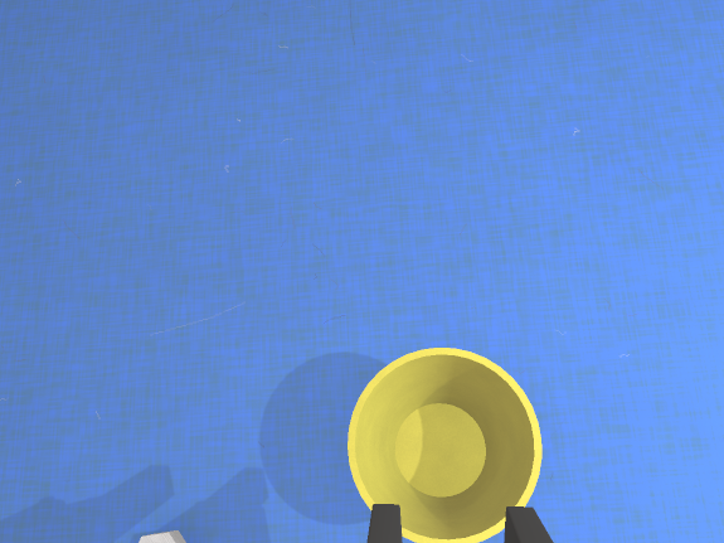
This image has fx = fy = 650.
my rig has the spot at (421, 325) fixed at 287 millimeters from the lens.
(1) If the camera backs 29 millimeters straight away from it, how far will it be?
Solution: Going by the figure you gave, it's 316 millimeters.
